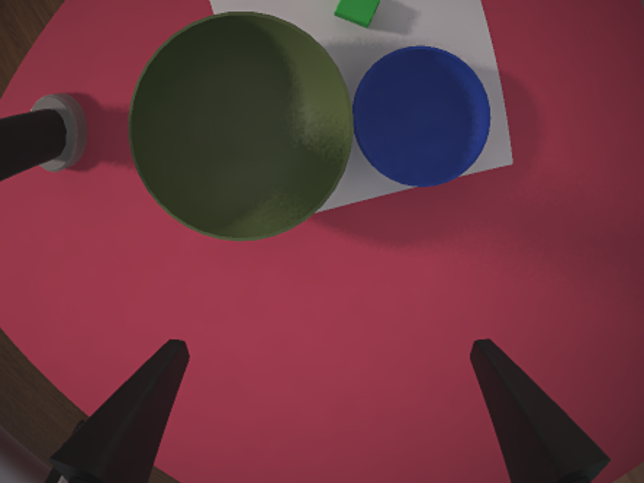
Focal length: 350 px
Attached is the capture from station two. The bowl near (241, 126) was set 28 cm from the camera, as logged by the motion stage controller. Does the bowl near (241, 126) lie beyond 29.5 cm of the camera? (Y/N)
N
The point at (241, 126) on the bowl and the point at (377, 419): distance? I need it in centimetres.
40.7
